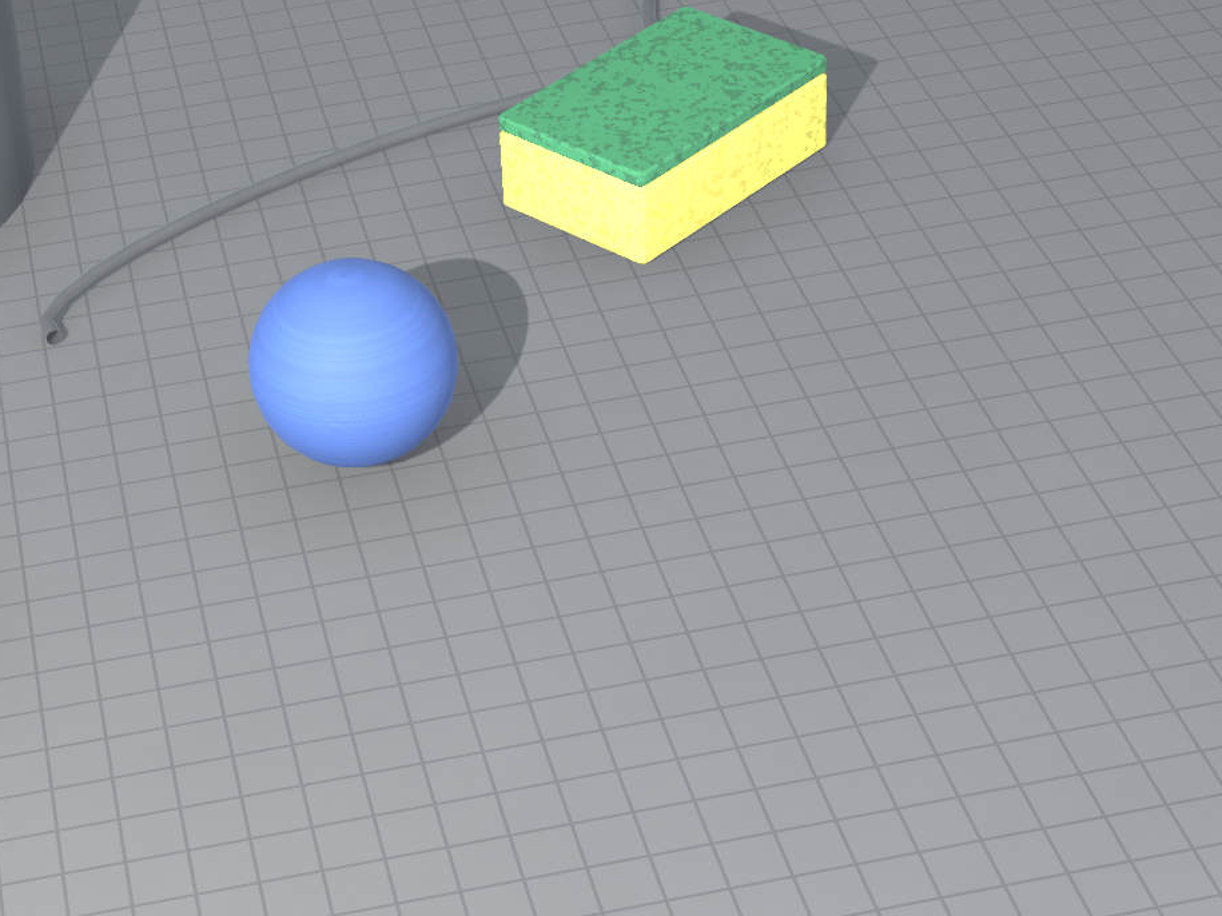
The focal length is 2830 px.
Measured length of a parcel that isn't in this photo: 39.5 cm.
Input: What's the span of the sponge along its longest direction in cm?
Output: It comes to about 11.9 centimetres.
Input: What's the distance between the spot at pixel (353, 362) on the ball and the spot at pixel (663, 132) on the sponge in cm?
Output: Roughly 18.5 centimetres.
